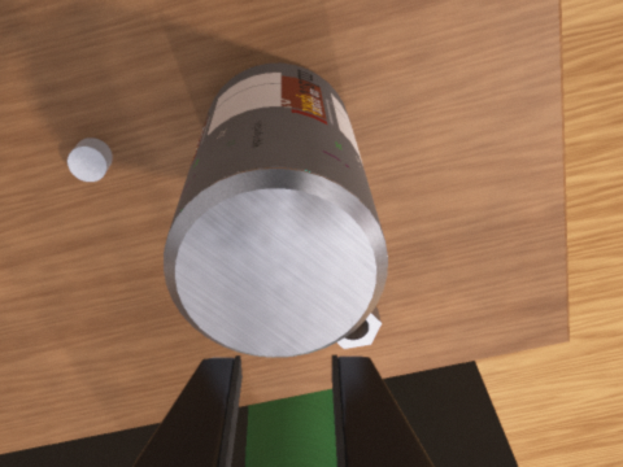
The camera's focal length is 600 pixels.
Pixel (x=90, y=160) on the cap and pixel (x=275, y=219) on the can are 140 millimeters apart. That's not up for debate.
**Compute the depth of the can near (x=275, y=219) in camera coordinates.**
Relative to the camera, the can near (x=275, y=219) sits at a depth of 162 millimeters.

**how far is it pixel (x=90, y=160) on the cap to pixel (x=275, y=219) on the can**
The distance from pixel (x=90, y=160) on the cap to pixel (x=275, y=219) on the can is 140 millimeters.

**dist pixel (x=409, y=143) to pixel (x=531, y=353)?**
A straight line from pixel (x=409, y=143) to pixel (x=531, y=353) would be 981 millimeters long.

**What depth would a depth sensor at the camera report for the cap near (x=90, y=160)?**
Relative to the camera, the cap near (x=90, y=160) sits at a depth of 266 millimeters.

